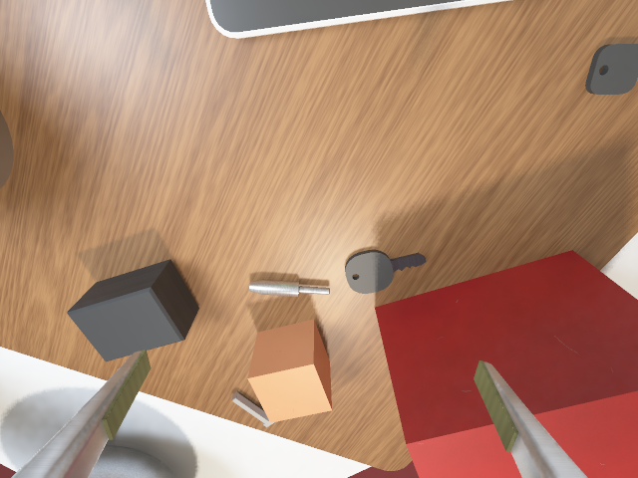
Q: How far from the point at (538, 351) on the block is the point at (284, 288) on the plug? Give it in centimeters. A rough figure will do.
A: 13
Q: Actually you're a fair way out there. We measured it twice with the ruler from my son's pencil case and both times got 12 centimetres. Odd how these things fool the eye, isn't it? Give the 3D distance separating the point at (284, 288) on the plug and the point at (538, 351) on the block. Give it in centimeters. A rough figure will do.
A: 12
